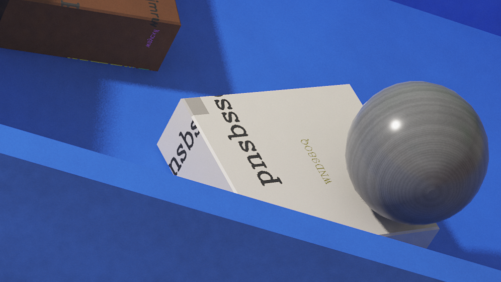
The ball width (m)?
0.056 m

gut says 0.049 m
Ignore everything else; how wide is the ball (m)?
0.056 m

